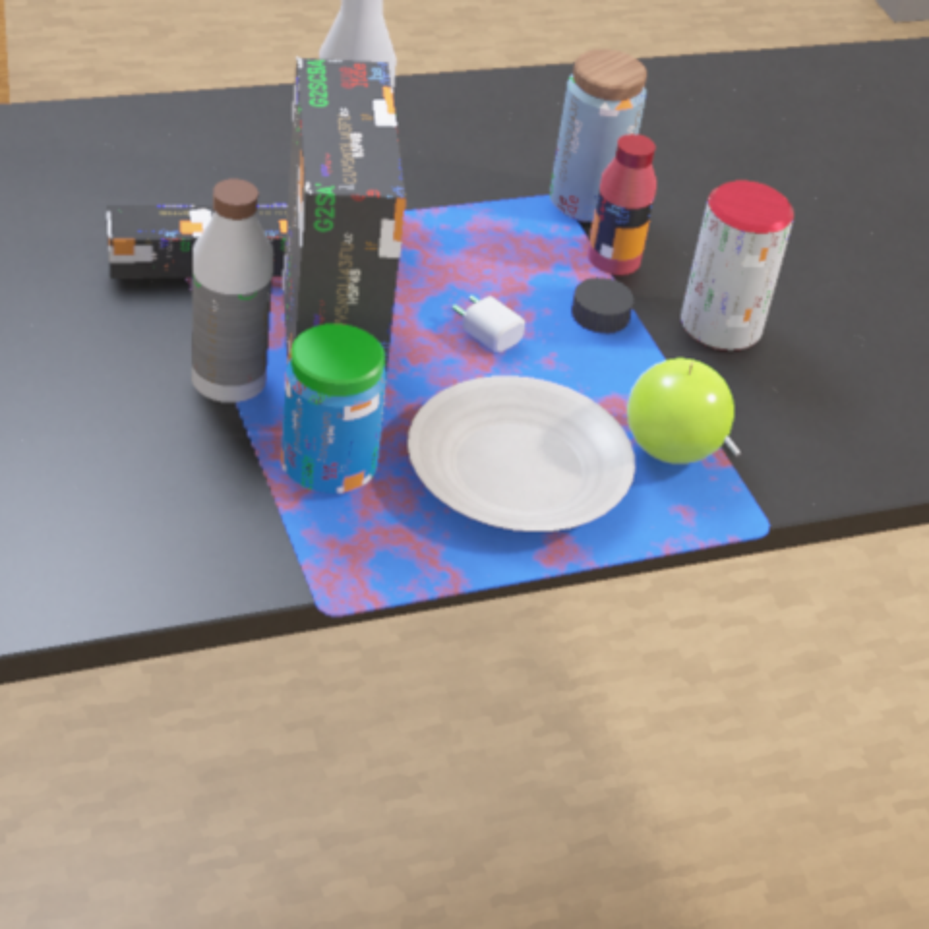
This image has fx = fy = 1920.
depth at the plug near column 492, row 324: 1.47 m.
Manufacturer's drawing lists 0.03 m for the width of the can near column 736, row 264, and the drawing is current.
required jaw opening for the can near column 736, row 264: 0.03 m.
